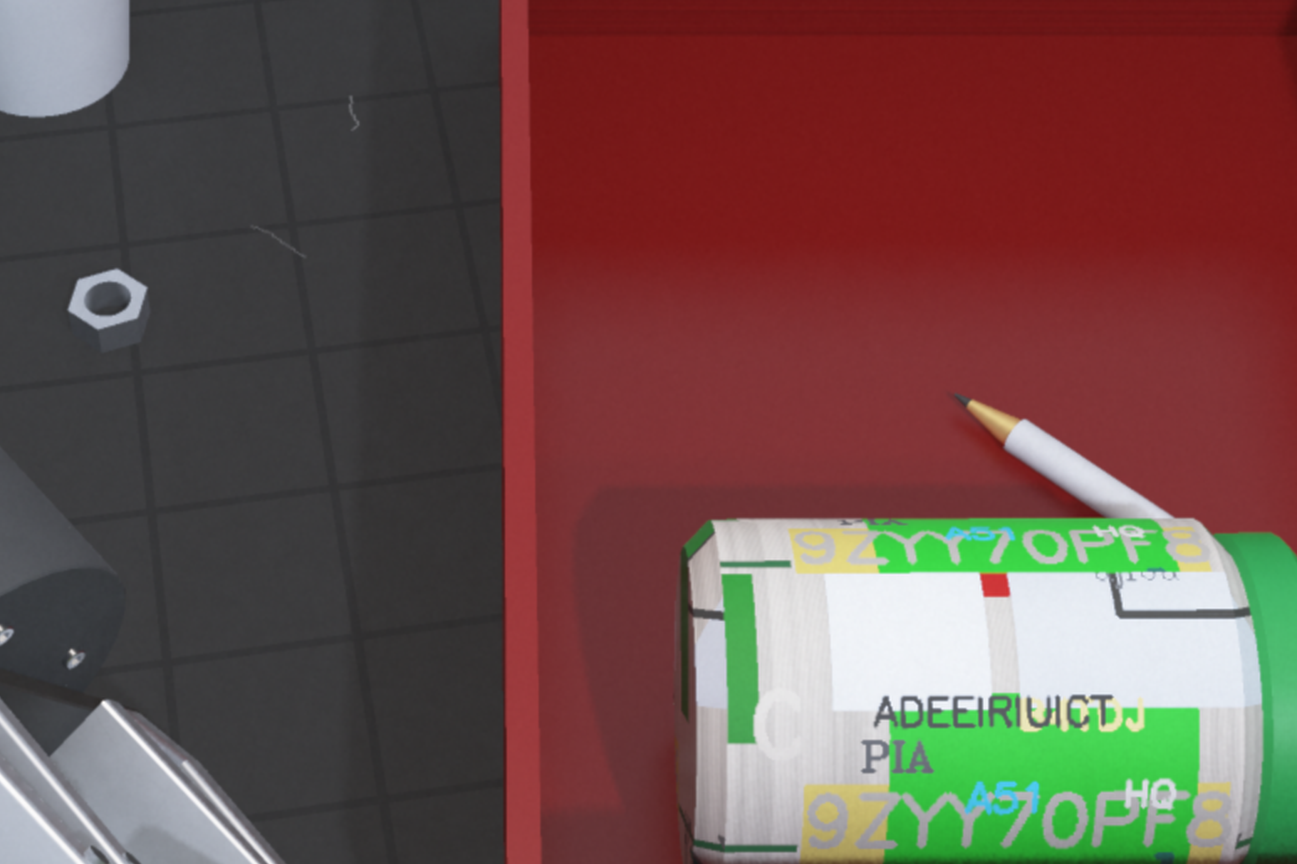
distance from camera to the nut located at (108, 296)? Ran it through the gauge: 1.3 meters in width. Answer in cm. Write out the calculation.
1.3 meters can't be right, so I'll go by the picture.
Actual size ≈ 2.2 cm
Edges: (71, 321), (148, 299)
Size in the image = √((148 - 71)² + (321 - 299)²) = 80 px
Focal length ≈ 2770 px
Distance = focal length × actual size / size in the image = 2770 × 2.2 / 80 = 76.2 cm
